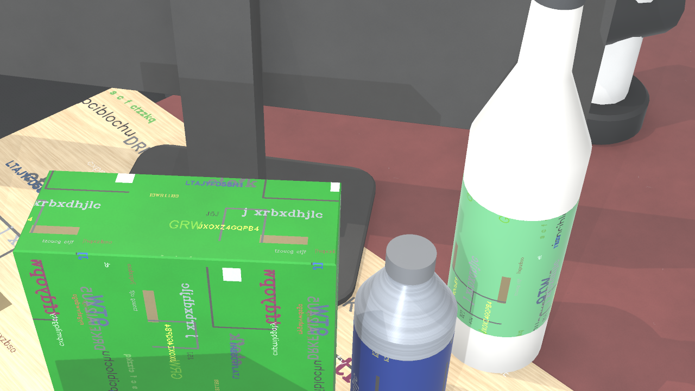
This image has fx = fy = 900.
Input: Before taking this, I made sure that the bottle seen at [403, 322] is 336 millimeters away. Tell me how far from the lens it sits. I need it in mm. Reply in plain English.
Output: The bottle seen at [403, 322] is at a depth of 336 millimeters.
